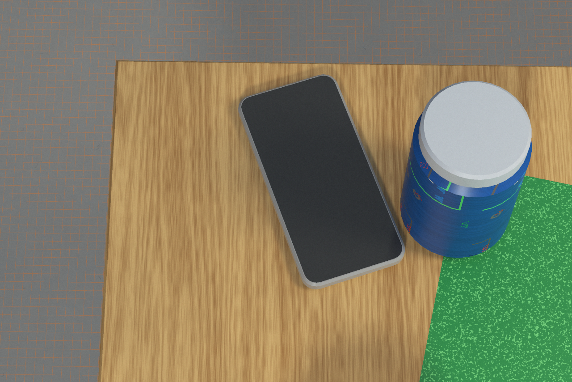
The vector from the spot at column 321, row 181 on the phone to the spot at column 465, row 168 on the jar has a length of 14.3 centimeters.
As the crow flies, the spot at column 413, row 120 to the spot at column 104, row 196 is 76.3 centimeters.
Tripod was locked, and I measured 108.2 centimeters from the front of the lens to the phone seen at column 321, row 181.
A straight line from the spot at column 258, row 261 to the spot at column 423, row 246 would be 10.7 centimeters long.
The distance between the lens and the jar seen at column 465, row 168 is 96.5 centimeters.
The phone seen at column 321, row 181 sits 108.2 centimeters from the camera.
